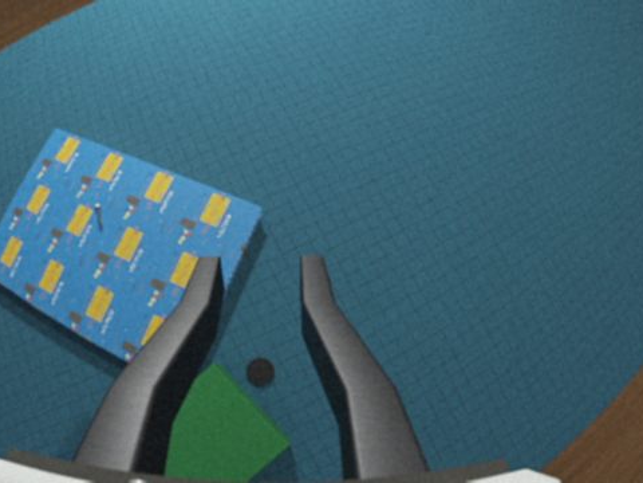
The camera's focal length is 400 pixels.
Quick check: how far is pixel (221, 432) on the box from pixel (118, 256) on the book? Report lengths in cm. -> 15.8
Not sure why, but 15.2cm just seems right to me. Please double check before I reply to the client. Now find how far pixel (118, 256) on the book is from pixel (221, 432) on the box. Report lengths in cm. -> 15.8
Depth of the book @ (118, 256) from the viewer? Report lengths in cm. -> 28.9
